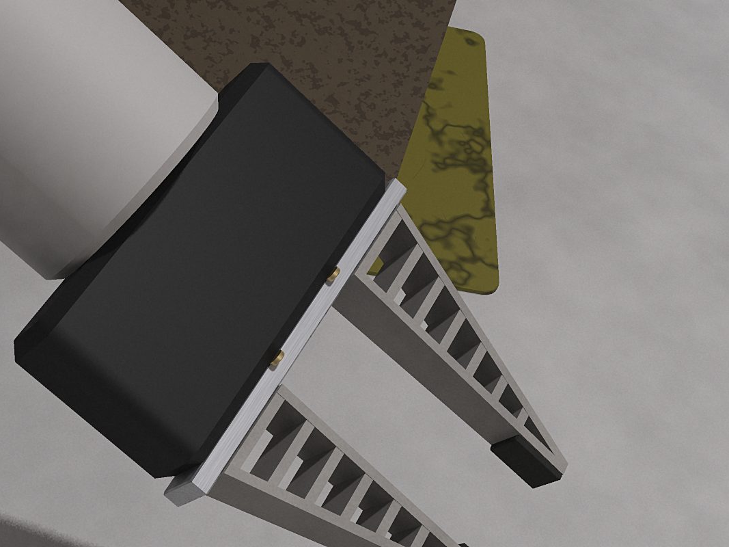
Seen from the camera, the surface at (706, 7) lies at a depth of 90.4 cm.
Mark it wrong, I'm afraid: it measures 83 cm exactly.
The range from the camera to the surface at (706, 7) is 83 cm.
